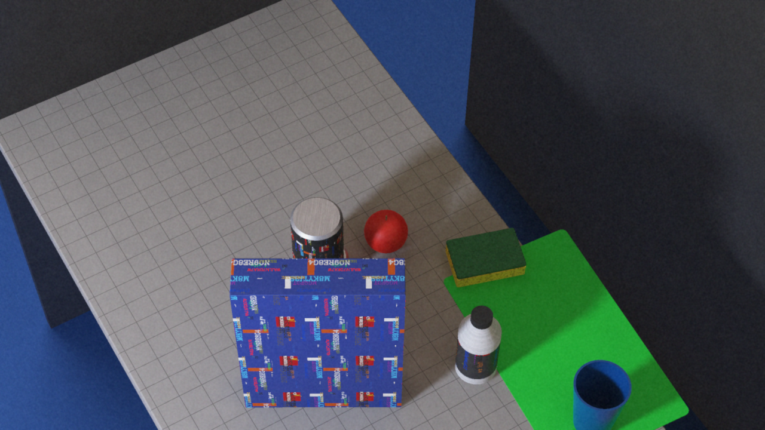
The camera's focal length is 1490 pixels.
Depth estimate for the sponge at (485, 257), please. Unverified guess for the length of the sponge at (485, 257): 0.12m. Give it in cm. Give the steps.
Physical span: about 10.9 cm
Opposite edges: (449, 264), (521, 250)
Span in pixels = sqrt((521 - 449)^2 + (264 - 250)^2) = 73 px
Depth = focal length * physical span / span in pixels = 1490 * 10.9 / 73 = 222.5 cm
